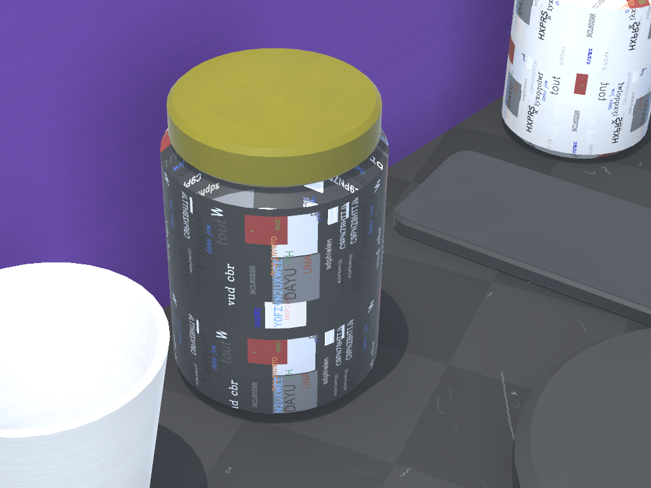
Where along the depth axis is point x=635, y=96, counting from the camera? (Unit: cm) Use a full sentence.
The range from the camera to point x=635, y=96 is 59.7 cm.

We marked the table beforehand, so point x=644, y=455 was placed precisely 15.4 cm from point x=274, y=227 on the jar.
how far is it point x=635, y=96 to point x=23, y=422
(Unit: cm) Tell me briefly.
Straight-line distance, point x=635, y=96 to point x=23, y=422: 34 cm.

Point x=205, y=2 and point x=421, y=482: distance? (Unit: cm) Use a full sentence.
The 3D distance between point x=205, y=2 and point x=421, y=482 comes to 19.7 cm.

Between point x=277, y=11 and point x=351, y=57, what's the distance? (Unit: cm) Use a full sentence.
Point x=277, y=11 and point x=351, y=57 are 6.2 cm apart.

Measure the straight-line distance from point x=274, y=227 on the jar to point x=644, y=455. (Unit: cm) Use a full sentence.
Measured in 3D, the distance from point x=274, y=227 on the jar to point x=644, y=455 is 15.4 cm.

